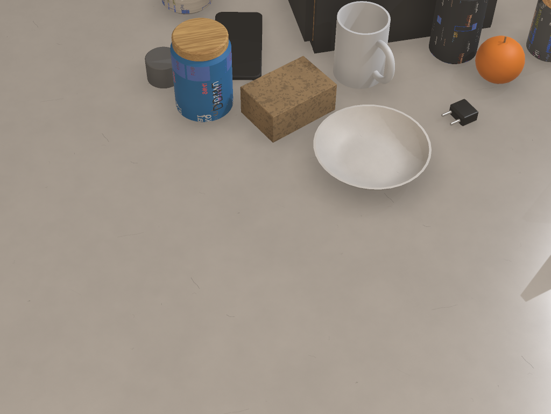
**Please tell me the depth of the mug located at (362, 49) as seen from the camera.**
1.234 meters

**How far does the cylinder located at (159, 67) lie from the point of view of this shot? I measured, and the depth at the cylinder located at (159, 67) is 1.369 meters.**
1.369 meters

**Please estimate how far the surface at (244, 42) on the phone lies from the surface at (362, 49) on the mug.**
0.212 meters

